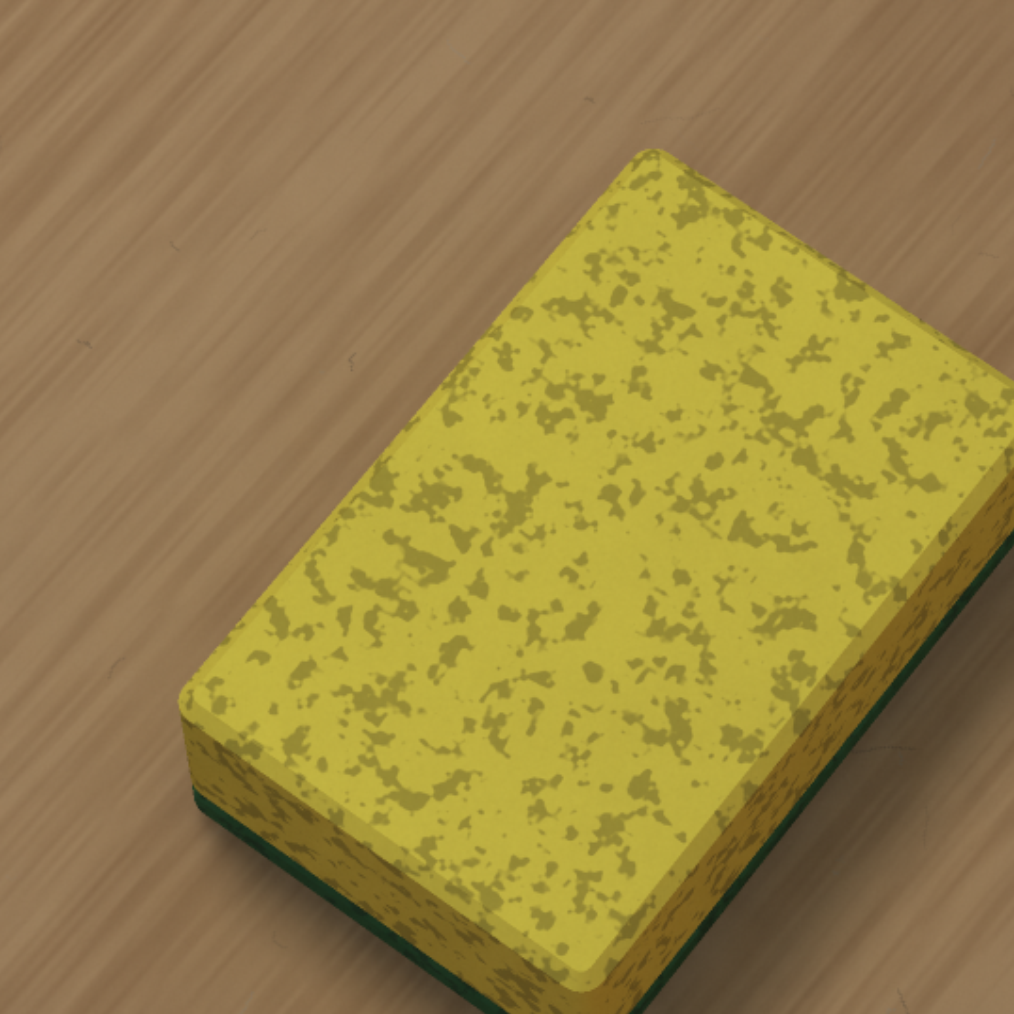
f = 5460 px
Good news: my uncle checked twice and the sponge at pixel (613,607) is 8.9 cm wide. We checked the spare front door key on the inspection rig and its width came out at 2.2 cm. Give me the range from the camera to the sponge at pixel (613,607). That's 86.1 cm.
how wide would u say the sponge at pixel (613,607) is You said it's 8.9 cm.
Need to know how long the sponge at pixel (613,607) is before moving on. 13.2 cm.
